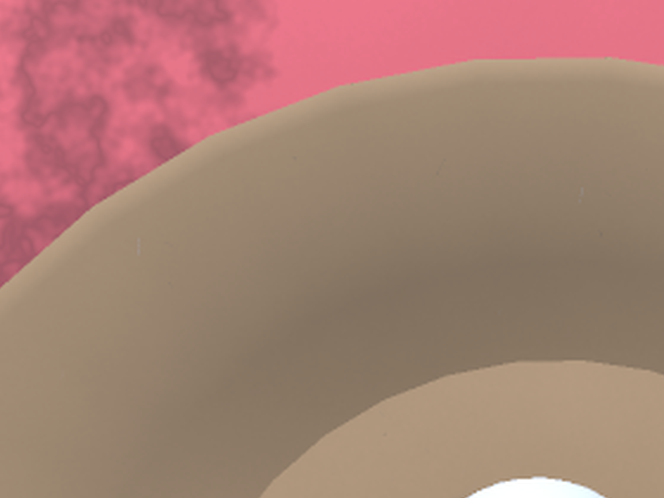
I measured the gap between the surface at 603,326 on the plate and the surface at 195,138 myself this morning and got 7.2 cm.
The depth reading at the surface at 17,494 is 21.7 cm.
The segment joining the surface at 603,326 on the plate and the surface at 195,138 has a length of 7.2 cm.
